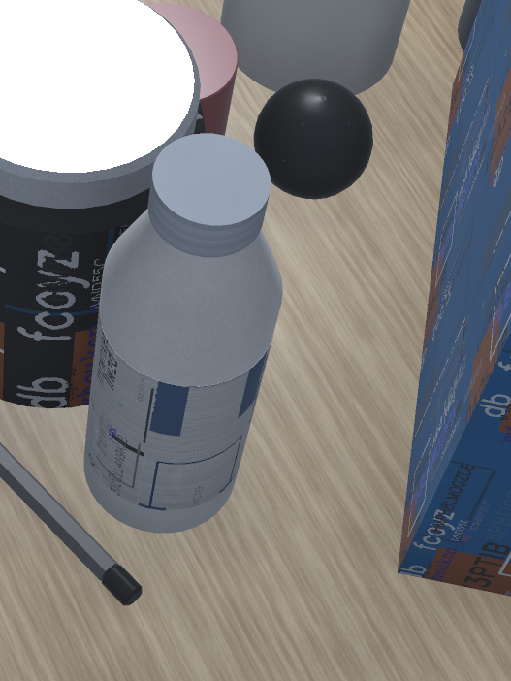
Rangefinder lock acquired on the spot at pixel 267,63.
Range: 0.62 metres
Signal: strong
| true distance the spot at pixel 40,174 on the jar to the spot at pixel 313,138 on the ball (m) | 0.15 |
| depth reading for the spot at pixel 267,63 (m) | 0.62 |
